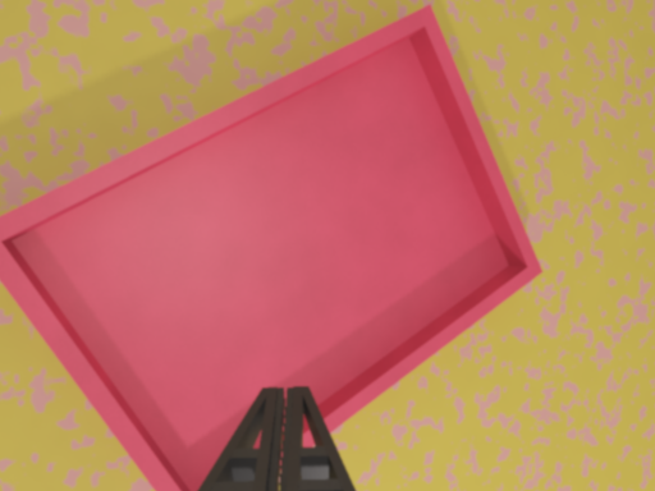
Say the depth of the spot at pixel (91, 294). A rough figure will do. The camera is 7 inches from the spot at pixel (91, 294).
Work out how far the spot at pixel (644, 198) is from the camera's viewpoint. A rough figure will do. Close to 11 inches.
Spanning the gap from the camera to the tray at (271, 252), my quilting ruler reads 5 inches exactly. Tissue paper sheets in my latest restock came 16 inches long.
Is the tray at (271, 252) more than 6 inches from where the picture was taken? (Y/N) N
